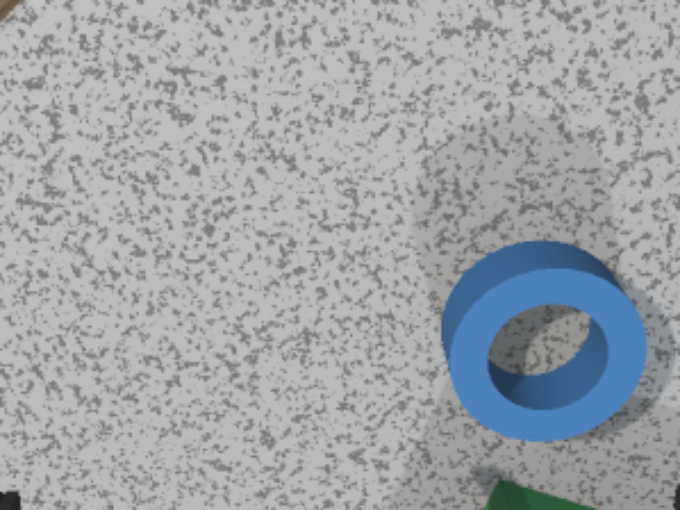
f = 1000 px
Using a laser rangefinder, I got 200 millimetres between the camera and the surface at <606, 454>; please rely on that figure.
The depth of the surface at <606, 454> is 200 millimetres.
